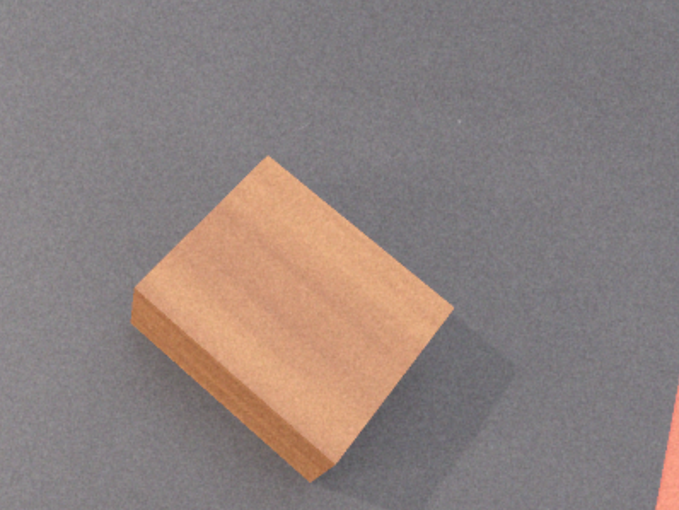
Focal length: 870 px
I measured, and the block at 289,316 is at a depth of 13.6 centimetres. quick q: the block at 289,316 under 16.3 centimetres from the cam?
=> yes
